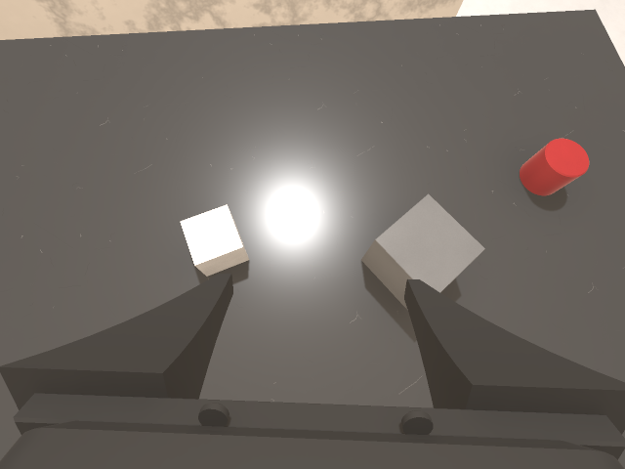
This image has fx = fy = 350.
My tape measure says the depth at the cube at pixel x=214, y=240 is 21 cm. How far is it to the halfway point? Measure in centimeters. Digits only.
10.5
